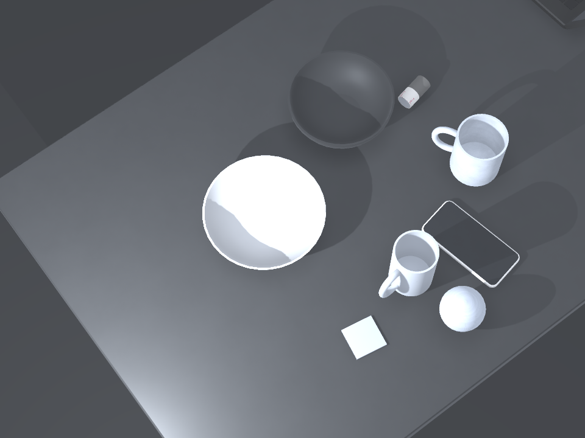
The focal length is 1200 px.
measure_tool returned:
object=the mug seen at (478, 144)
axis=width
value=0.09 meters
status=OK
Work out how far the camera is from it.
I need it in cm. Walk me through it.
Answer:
True span ≈ 9.0 cm (given)
Edge pixels: (449, 159), (508, 139)
Span in pixels = √((508 − 449)² + (159 − 139)²) = 62 px
Distance from the camera = focal length × true span ÷ span in pixels = 1200 × 9.0 ÷ 62 = 174.2 cm
